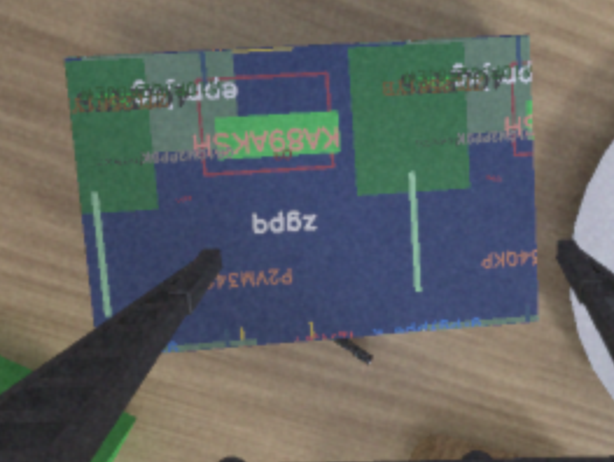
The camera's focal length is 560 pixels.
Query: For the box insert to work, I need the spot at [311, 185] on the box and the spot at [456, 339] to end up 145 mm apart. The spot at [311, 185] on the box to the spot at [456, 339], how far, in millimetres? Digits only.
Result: 140
